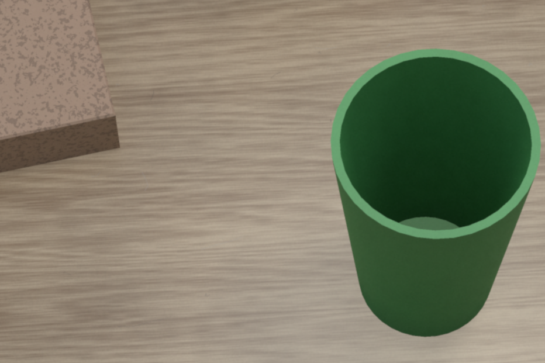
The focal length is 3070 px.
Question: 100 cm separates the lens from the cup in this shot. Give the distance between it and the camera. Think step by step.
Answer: Distance from the camera = 100.0 cm (given)
No estimate is needed, so the answer is 100.0 cm.
